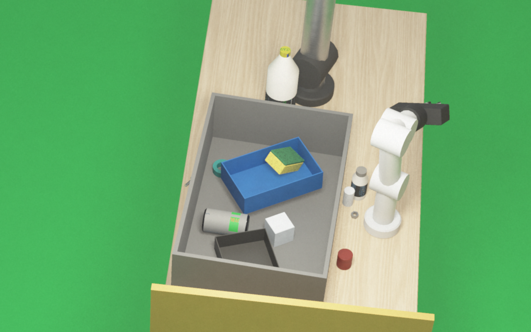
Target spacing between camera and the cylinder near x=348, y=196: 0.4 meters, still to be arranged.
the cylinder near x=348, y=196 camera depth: 4.7 meters
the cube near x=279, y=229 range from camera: 4.5 meters
